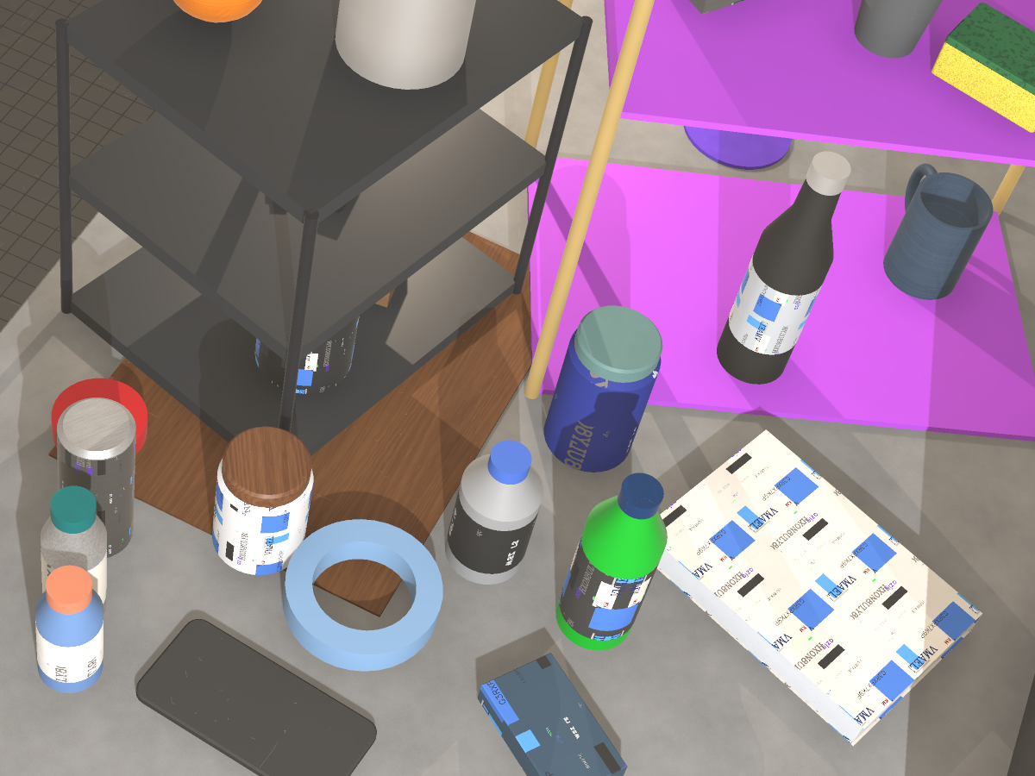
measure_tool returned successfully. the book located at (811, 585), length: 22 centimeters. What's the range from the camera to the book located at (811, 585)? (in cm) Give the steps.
Physical span = 22.0 cm, as given
Edge pixels: (700, 482), (918, 680)
Span in the image = √((918 - 700)² + (680 - 482)²) = 294 px
Focal length ≈ 1940 px
Distance from the camera = focal length × physical span / span in the image = 1940 × 22.0 / 294 = 145.2 cm
